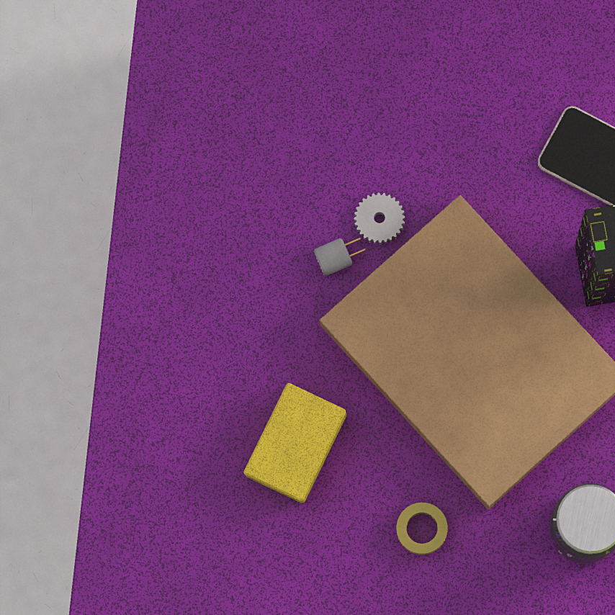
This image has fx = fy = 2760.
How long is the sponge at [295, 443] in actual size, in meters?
0.11

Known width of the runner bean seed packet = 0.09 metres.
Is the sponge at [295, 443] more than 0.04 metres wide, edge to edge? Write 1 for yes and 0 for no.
1

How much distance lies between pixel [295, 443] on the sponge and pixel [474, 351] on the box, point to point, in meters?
0.21

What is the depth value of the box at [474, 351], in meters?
2.83

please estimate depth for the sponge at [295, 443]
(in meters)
2.82

